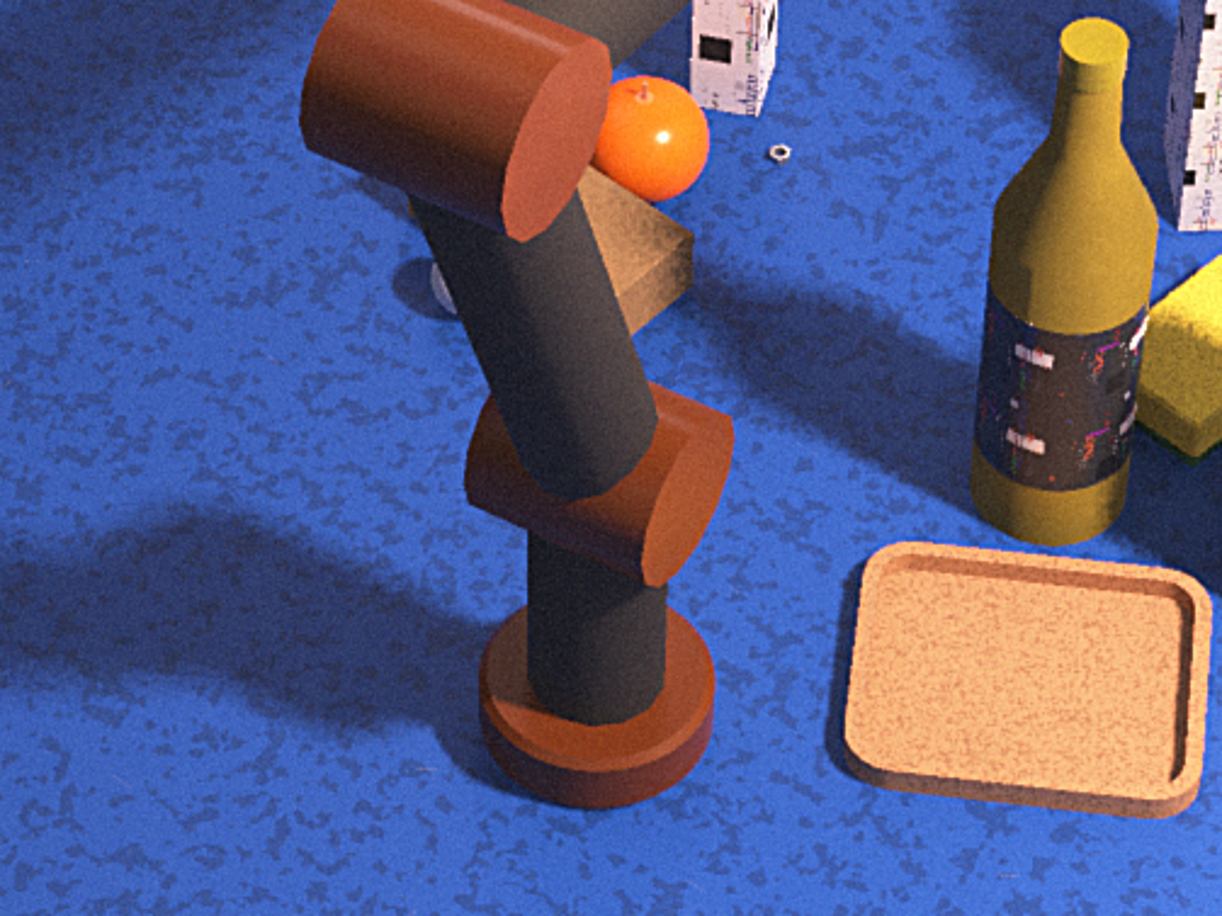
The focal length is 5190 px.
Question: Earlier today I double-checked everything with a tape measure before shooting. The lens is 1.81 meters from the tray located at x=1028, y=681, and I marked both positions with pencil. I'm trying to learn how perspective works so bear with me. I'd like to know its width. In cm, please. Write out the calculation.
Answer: Depth ≈ 181.0 cm (from the question)
Edges: (854, 660), (1207, 699)
Span in the image = √((1207 − 854)² + (699 − 660)²) = 355 px
Actual span = depth × span in the image ÷ focal length = 181.0 × 355 ÷ 5190 = 12.4 cm
